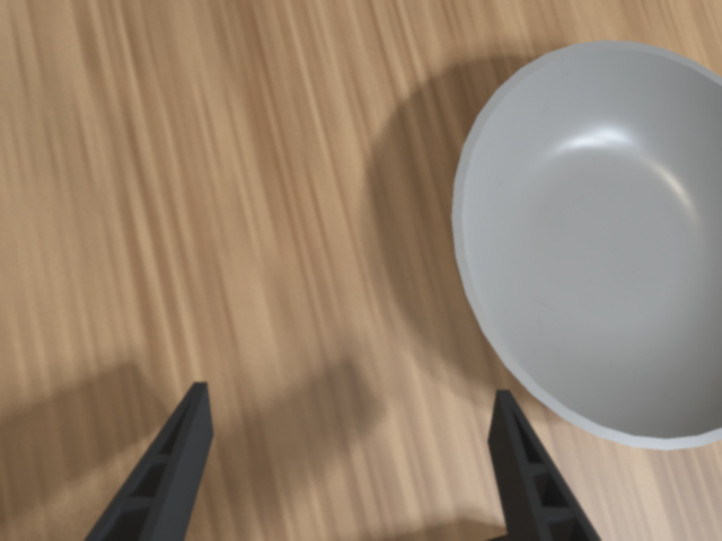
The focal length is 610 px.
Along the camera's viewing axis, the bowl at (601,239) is 207mm out.
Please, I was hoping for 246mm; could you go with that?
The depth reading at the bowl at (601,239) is 207mm.
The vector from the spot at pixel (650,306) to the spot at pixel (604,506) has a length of 67mm.
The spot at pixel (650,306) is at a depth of 206mm.
